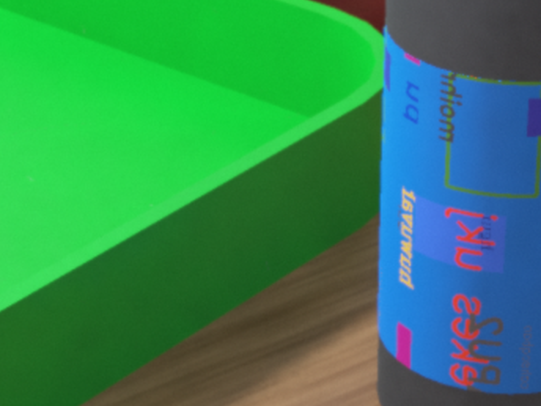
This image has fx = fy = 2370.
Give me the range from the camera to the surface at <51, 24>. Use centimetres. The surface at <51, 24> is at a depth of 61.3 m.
It looks closer to 61.3cm, so I'd double-check that 61.3 m.
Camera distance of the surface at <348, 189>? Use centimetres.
~51.6cm
